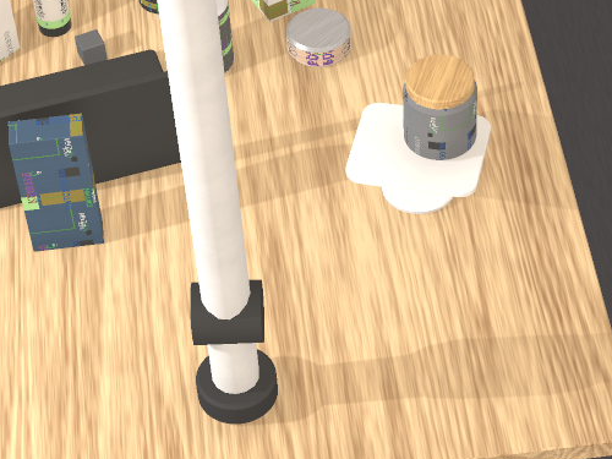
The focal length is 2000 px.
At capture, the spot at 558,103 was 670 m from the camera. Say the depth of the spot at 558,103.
That 670 m doesn't fit this picture. I'd estimate 3.61 m.

